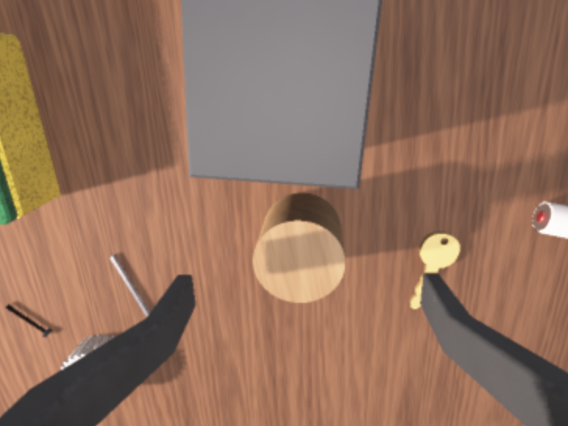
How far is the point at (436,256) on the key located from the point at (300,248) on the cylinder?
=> Approx. 75 mm.
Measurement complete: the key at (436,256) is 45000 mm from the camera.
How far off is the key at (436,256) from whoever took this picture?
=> About 195 mm, going by the photo. Is 45000 mm a typo?
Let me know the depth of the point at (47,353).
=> Approx. 242 mm.
